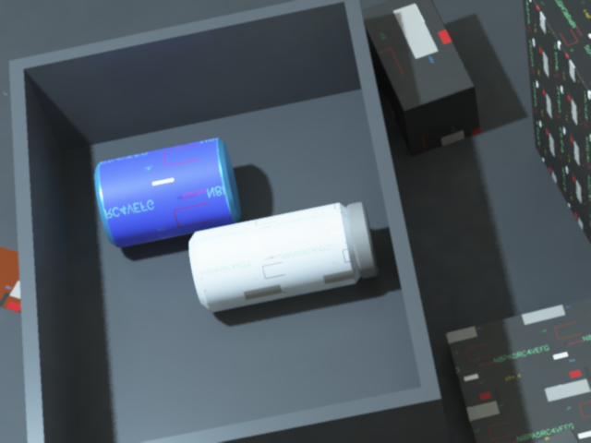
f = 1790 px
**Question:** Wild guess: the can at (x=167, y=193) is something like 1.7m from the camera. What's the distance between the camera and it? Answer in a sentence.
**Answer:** Relative to the camera, the can at (x=167, y=193) sits at a depth of 1.47m.

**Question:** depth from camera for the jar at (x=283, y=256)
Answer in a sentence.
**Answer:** The scene depth at the jar at (x=283, y=256) is 1.42m.

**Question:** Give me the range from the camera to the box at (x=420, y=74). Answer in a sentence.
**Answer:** The distance from the camera to the box at (x=420, y=74) is 1.5m.

